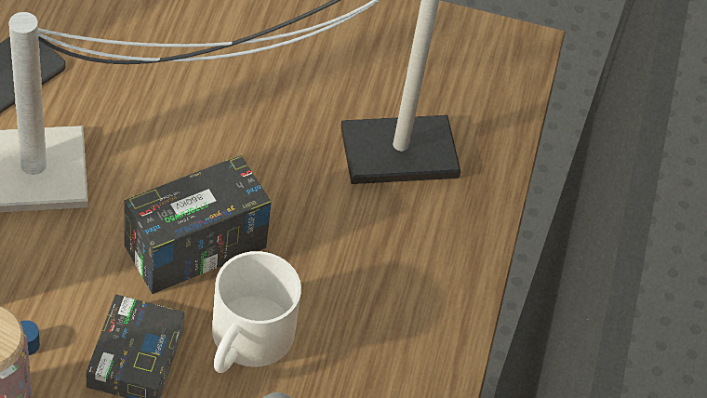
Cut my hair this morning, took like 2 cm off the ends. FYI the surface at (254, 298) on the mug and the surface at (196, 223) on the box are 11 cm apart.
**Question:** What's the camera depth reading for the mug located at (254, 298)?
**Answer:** The depth is 180 cm.

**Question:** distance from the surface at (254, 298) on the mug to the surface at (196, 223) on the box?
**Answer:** It comes to 11 cm.

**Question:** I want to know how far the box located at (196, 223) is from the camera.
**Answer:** That's 175 cm.

